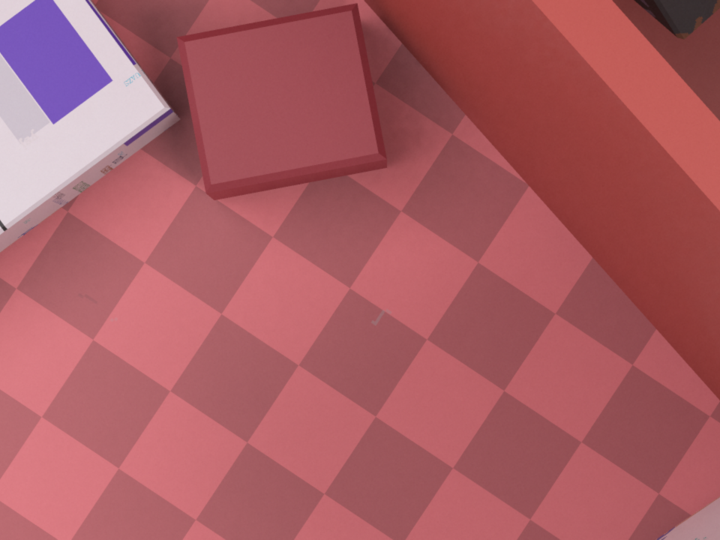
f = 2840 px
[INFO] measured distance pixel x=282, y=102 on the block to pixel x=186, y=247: 4.6 cm
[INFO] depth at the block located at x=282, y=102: 56 cm
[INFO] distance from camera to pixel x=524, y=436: 58.8 cm
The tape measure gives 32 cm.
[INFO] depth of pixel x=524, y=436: 32 cm
